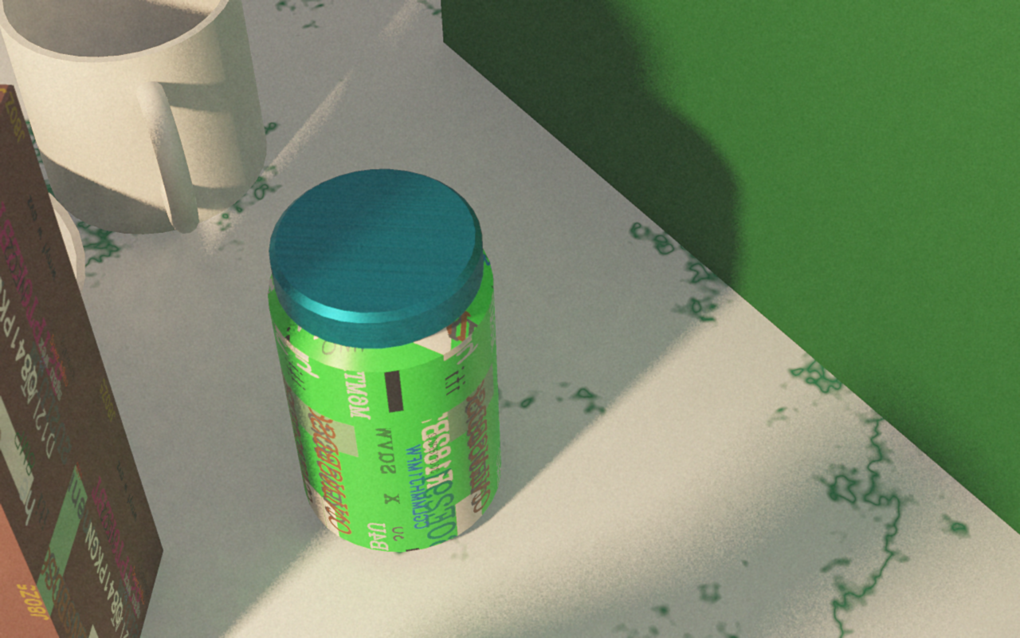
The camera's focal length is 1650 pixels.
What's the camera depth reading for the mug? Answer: 58.4 cm from the camera.
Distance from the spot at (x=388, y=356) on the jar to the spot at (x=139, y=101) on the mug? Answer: Roughly 17.6 cm in a straight line.
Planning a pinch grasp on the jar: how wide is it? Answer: About 6.4 cm across.
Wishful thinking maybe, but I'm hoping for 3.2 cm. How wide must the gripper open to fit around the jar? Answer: Just about 6.4 cm.
